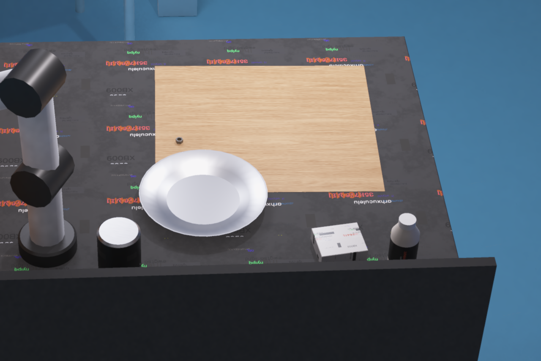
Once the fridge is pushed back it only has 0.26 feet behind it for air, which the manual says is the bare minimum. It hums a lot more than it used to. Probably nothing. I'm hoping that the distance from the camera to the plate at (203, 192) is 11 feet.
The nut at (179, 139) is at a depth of 9.7 feet.
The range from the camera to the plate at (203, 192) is 9.3 feet.
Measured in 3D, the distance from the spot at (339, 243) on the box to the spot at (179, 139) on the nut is 1.4 feet.
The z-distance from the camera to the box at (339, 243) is 8.9 feet.
